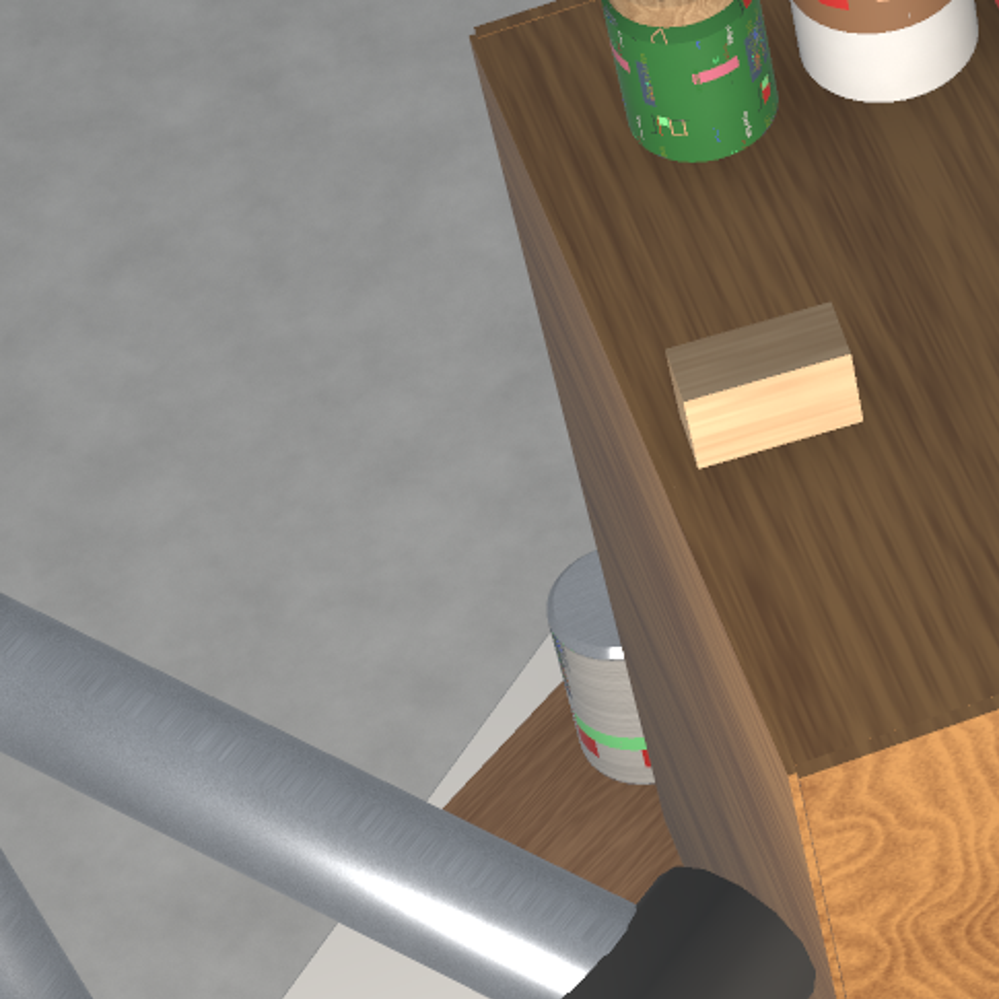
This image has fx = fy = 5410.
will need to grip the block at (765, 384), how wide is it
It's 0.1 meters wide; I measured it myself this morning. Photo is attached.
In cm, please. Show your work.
Real size ≈ 10.0 cm (as stated)
So the width is 10.0 cm.
